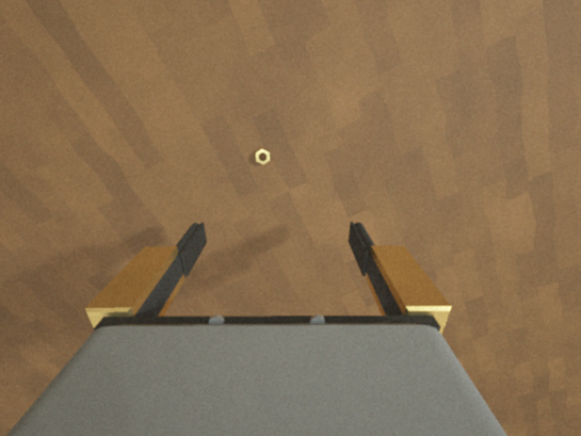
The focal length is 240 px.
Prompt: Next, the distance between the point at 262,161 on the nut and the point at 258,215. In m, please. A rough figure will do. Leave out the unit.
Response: 0.05

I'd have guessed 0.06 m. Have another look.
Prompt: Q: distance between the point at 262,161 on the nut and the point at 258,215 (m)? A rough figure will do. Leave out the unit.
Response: 0.05

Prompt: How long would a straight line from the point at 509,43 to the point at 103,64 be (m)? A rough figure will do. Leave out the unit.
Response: 0.26

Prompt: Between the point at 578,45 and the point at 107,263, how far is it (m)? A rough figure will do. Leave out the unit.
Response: 0.38

